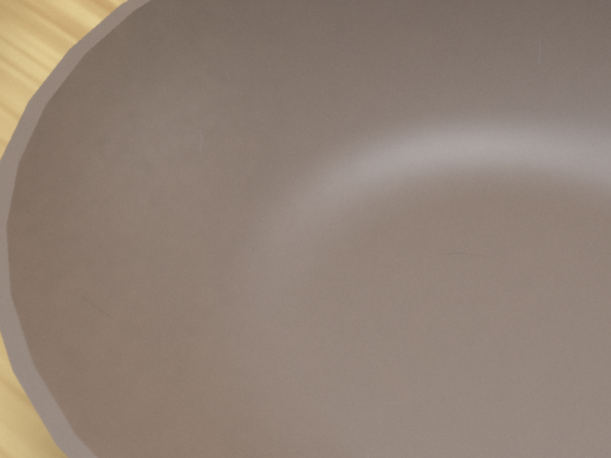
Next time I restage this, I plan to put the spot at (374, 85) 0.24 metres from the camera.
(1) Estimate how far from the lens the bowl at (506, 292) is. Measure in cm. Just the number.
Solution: 28.6
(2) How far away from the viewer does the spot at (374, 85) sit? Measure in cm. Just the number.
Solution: 31.3
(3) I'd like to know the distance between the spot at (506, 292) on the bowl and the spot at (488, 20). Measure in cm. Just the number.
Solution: 6
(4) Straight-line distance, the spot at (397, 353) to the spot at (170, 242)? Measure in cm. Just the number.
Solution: 4.3
